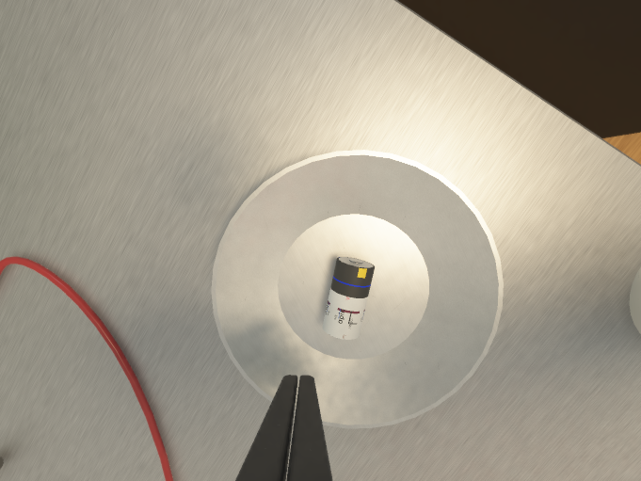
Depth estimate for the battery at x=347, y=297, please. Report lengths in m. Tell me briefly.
Measured from the camera, the battery at x=347, y=297 is 0.217 metres away.
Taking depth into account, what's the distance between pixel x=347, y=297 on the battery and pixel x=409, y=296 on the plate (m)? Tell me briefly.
Going straight from pixel x=347, y=297 on the battery to pixel x=409, y=296 on the plate covers 0.053 metres.
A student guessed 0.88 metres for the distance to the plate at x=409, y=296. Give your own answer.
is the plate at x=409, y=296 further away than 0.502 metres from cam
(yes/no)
No.
